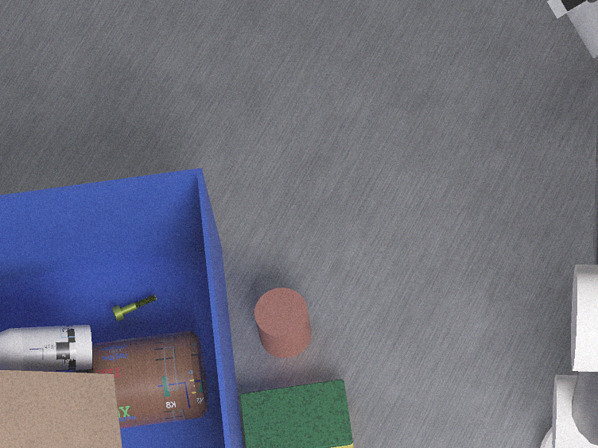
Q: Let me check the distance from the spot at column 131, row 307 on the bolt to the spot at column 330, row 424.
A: 0.24 m
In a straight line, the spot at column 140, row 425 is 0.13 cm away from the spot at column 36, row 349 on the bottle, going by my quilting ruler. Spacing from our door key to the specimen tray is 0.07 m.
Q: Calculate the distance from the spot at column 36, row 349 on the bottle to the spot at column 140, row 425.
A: That 0.13 cm doesn't fit this picture. I'd estimate 0.13 m.
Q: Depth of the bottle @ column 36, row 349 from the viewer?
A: 1.71 m
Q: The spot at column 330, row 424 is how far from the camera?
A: 1.75 m
